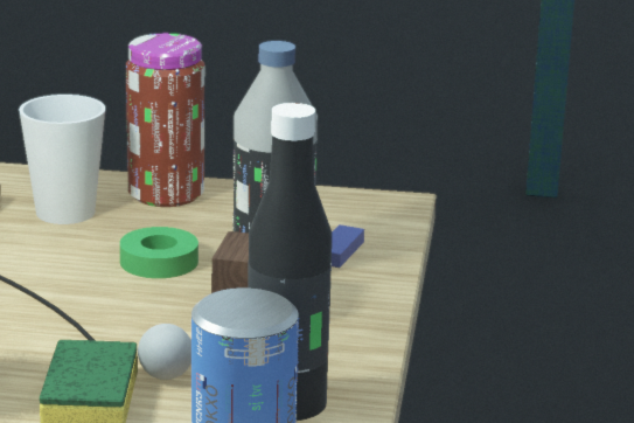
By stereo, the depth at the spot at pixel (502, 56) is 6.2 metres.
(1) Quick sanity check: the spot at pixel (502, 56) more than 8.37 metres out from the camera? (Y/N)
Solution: N
